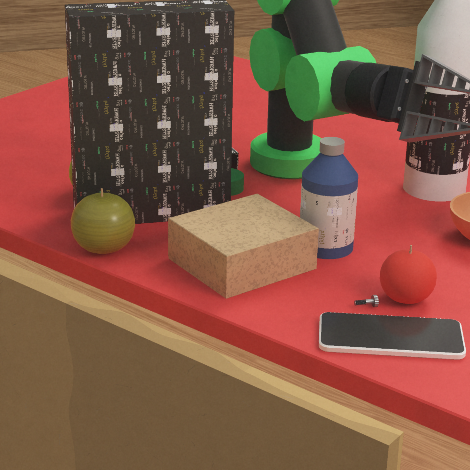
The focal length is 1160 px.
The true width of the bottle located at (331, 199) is 0.07 m.
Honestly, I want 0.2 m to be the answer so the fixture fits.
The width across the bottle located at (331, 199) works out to 0.07 m.
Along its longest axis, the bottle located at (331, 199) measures 0.15 m.
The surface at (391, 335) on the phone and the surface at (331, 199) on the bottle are 0.22 m apart.
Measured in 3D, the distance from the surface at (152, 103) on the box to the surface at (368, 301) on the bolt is 0.37 m.
